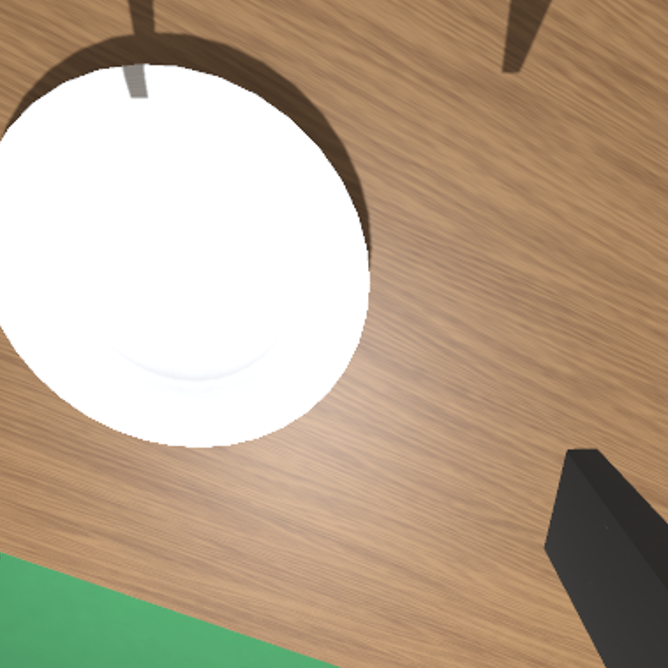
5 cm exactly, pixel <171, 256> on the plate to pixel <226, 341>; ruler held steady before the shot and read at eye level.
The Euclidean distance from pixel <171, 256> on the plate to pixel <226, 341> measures 5 cm.
